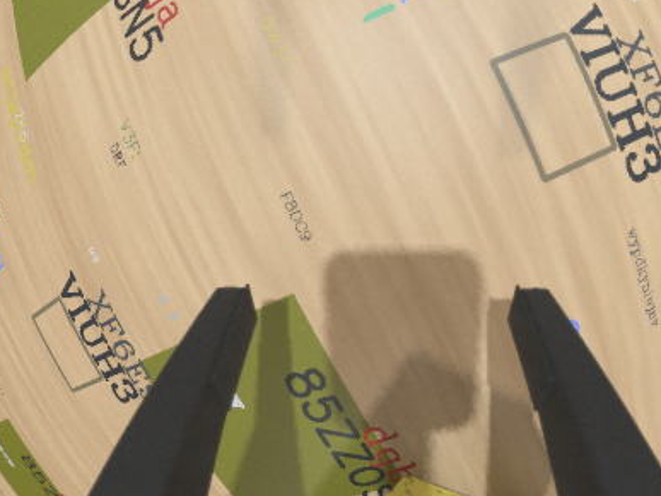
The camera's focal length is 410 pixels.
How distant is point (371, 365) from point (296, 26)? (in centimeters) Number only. 10.3
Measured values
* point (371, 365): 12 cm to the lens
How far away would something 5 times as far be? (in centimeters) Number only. 60
